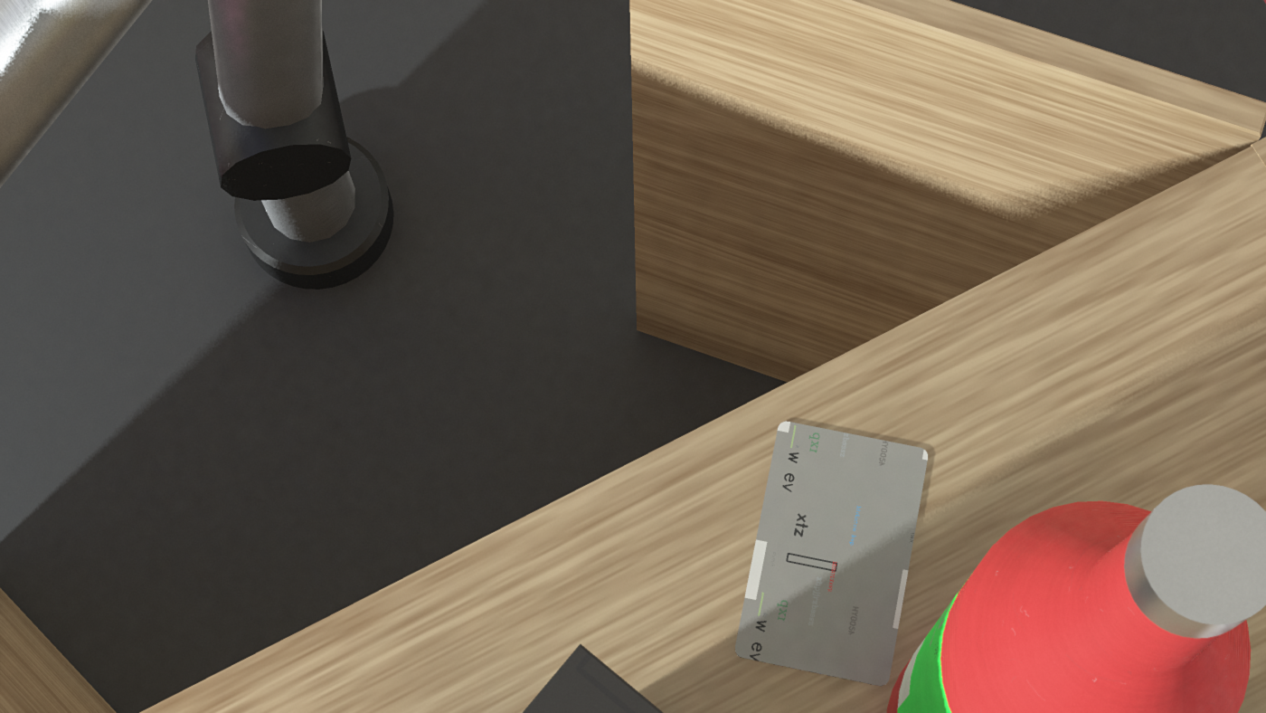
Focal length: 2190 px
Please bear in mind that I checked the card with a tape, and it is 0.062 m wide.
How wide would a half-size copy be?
0.031 m.
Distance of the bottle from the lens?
0.579 m.
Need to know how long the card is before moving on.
0.099 m.
